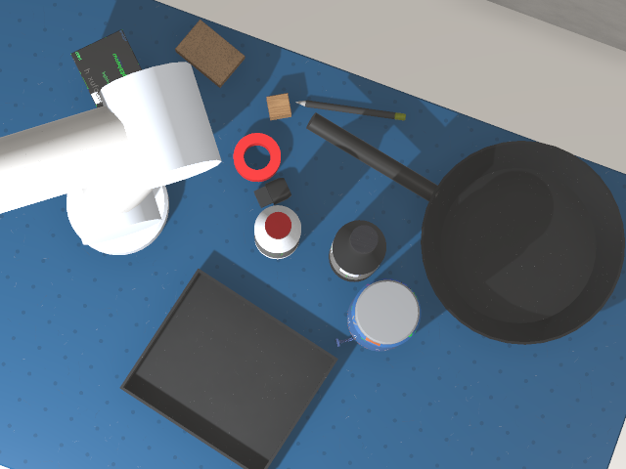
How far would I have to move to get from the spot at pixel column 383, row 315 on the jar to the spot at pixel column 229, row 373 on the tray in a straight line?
0.2m
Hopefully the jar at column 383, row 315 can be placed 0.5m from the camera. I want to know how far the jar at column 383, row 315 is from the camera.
2.2m
